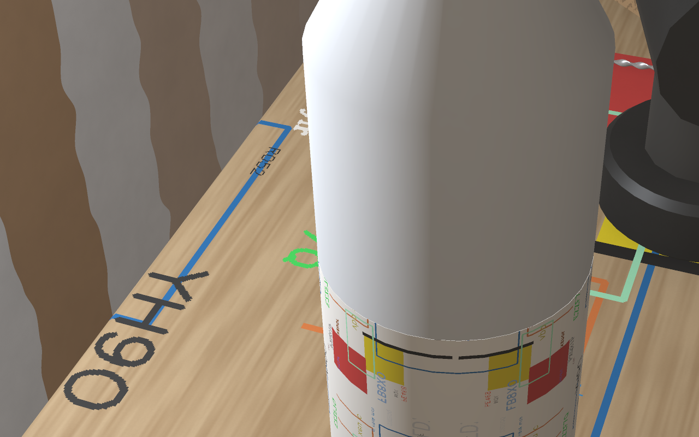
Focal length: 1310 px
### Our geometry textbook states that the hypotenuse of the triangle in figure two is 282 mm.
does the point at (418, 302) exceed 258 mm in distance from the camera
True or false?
True.

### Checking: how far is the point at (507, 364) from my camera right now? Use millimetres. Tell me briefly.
The depth of the point at (507, 364) is 396 mm.

